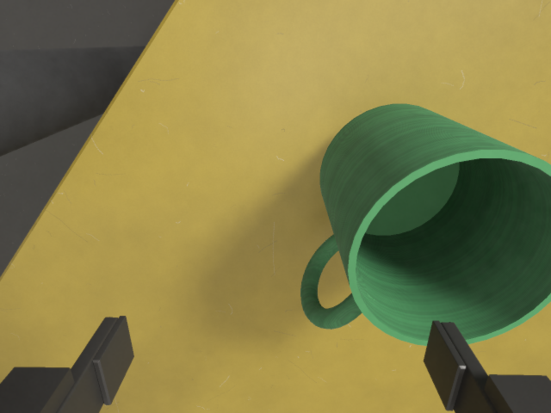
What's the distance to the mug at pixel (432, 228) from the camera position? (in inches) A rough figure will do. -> about 9 inches
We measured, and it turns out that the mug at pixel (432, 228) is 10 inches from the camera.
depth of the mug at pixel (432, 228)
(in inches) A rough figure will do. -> 10 inches
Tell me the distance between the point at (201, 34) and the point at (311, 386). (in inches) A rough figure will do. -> about 13 inches
